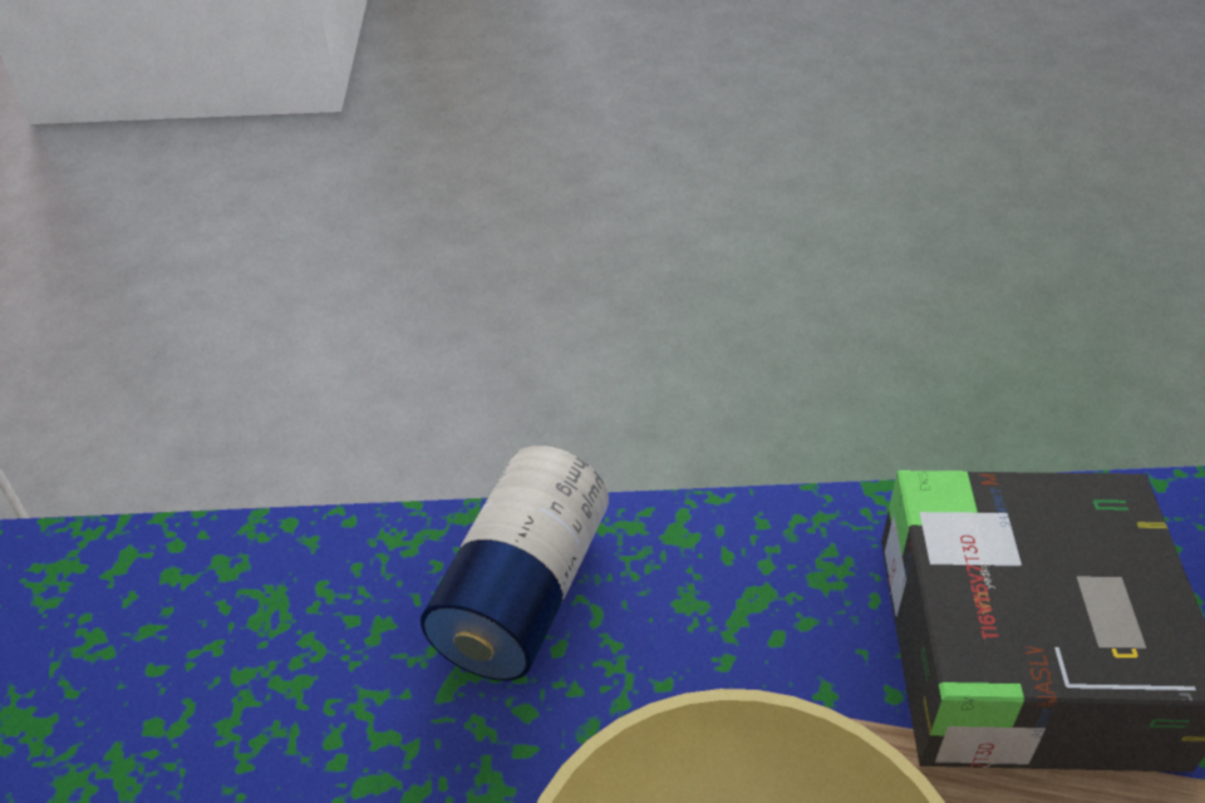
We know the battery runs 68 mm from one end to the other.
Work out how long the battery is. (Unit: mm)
68 mm
